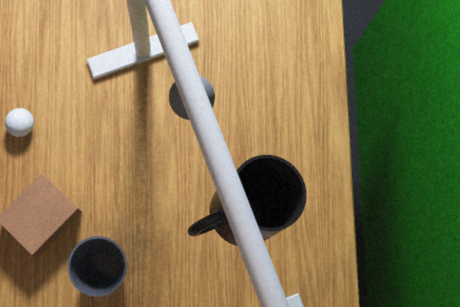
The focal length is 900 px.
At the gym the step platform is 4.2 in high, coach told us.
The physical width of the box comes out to 3.4 in.
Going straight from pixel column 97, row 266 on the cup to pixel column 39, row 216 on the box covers 4.3 in.
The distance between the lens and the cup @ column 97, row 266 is 48 in.
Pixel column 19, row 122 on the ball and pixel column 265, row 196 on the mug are 17.9 in apart.
